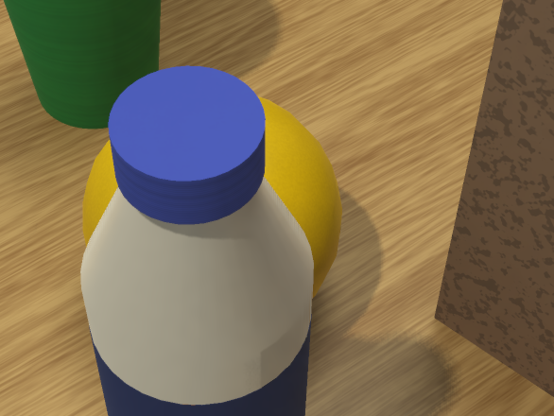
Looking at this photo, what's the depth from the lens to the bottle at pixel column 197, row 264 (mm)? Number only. 227
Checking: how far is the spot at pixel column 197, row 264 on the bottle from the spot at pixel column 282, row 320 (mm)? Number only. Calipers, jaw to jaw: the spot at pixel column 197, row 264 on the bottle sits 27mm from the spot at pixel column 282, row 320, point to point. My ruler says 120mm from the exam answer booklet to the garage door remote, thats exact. 27
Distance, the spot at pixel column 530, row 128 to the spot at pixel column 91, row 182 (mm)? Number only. 132
